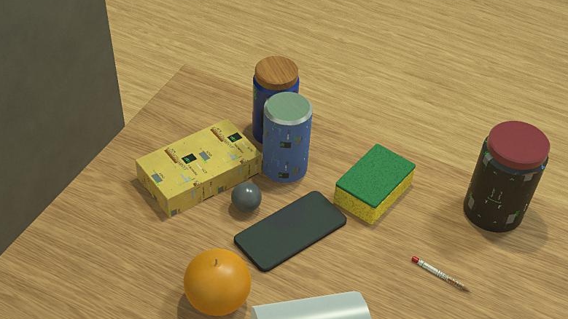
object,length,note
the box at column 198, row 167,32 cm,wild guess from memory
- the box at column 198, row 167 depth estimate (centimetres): 109
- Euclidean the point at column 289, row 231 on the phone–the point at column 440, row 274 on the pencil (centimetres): 21
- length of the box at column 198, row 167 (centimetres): 16
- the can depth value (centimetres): 105
